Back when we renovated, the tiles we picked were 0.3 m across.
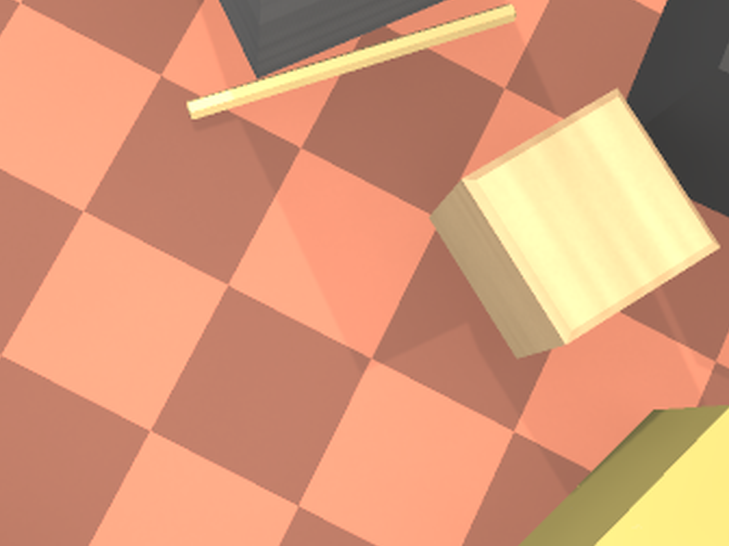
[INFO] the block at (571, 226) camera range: 0.128 m
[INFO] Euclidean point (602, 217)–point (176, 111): 0.065 m
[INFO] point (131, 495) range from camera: 0.14 m
